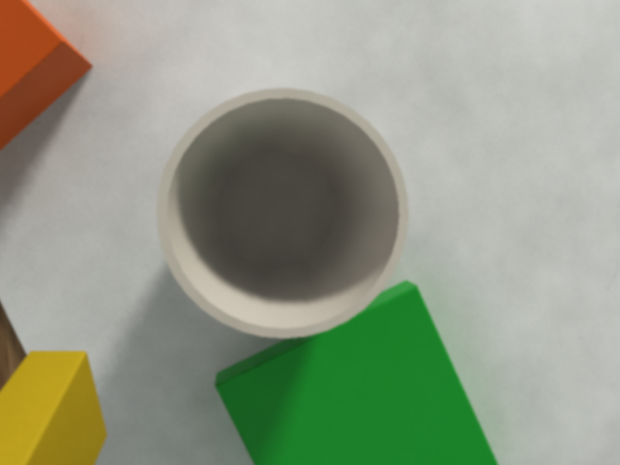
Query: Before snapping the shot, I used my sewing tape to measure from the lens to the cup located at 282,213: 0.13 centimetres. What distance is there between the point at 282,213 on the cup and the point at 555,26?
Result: 14 centimetres
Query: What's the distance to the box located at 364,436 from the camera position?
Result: 28.7 centimetres
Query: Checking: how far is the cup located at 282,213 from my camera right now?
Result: It looks closer to 29.8 centimetres, so I'd double-check that 0.13 centimetres.
